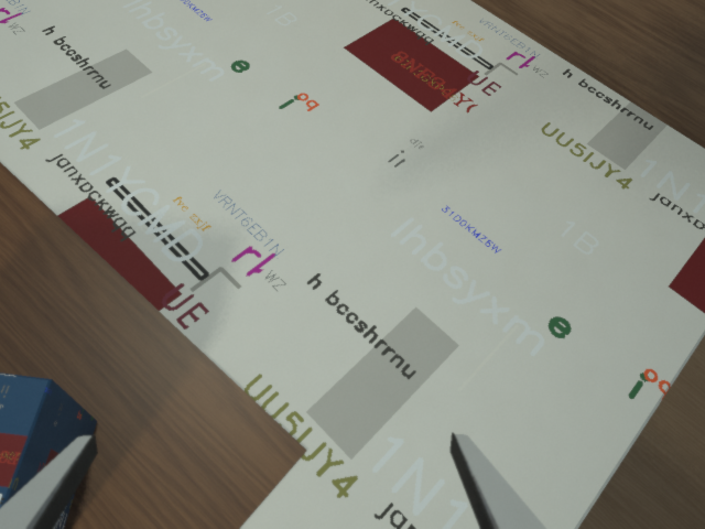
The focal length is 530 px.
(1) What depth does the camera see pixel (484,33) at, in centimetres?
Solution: That's 44.3 cm.
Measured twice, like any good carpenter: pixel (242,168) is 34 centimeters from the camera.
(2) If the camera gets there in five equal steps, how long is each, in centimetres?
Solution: That comes to 6.8 cm.
